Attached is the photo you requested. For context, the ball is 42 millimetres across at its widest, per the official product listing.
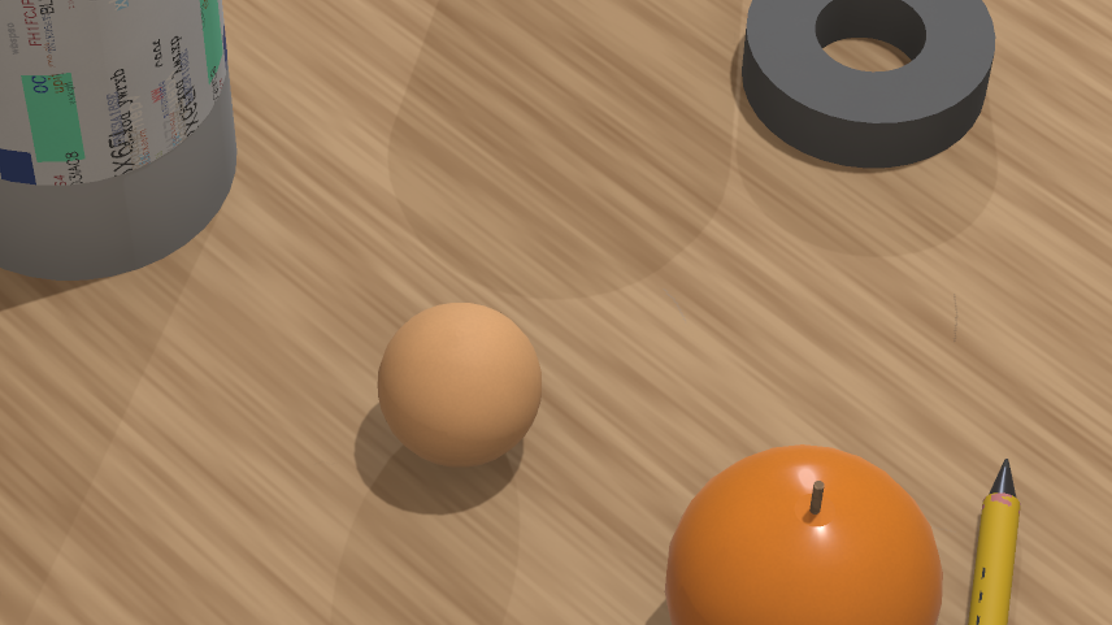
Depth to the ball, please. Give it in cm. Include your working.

True size = 4.2 cm (as stated)
Edges: (378, 385), (541, 385)
Apparent size = 541 - 378 = 163 px
Focal length ≈ 2850 px
Depth = focal length × true size / apparent size = 2850 × 4.2 / 163 = 73.4 cm
